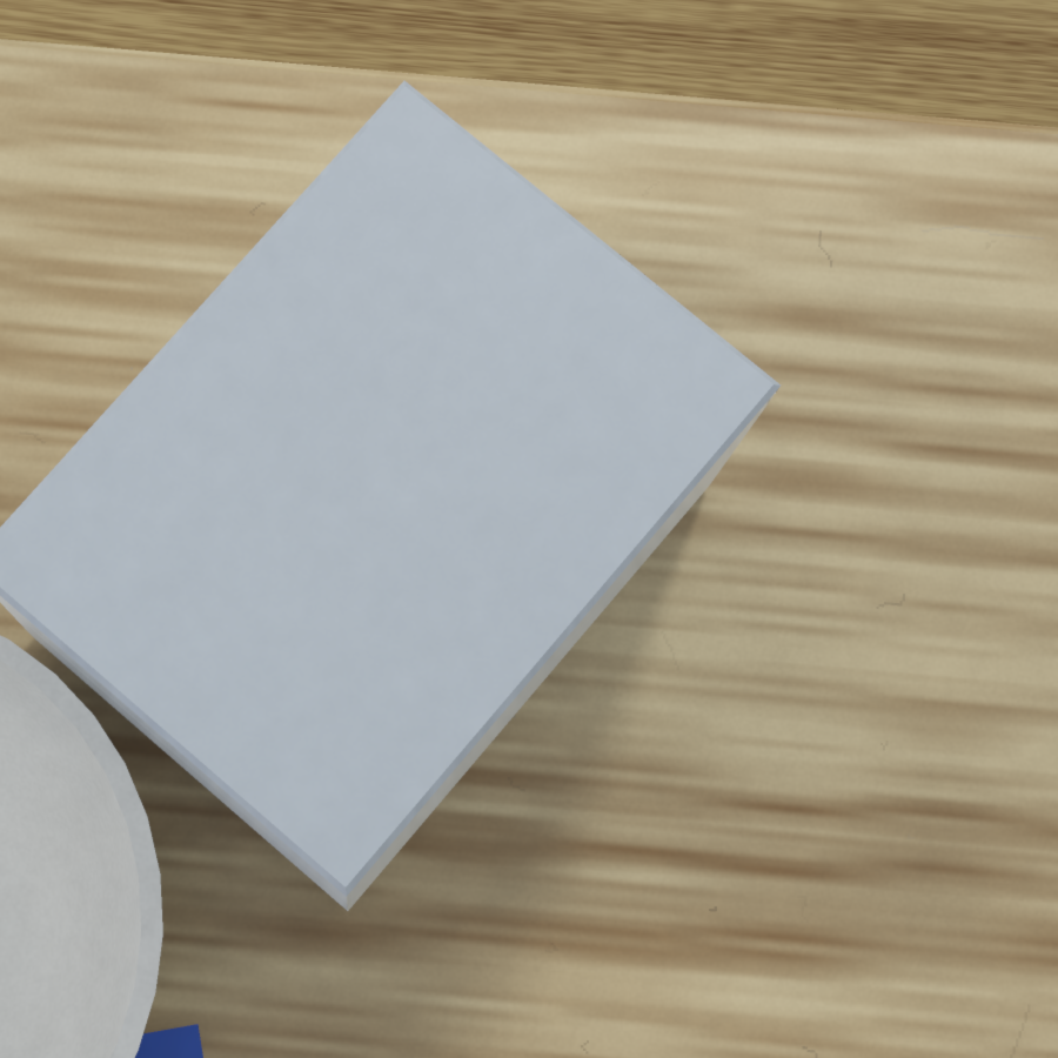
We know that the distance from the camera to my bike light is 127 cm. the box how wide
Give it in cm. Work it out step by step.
Depth ≈ 30.0 cm
Edge pixels: (154, 740), (590, 232)
Span in the image = √((590 - 154)² + (740 - 232)²) = 669 px
Focal length ≈ 2340 px
True span = depth × span in the image / focal length = 30.0 × 669 / 2340 = 8.6 cm
